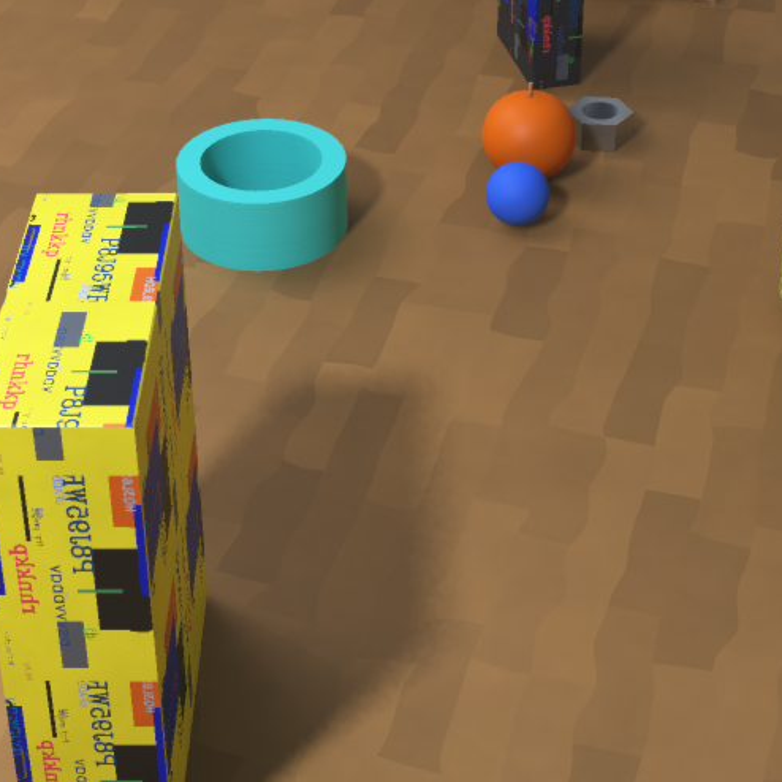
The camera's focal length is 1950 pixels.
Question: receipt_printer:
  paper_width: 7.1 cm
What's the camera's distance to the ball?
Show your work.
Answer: Physical span ~ 3.8 cm
Endpoints: (486, 193), (548, 193)
Span in the image = 548 - 486 = 62 px
Distance = focal length * physical span / span in the image = 1950 * 3.8 / 62 = 119.5 cm
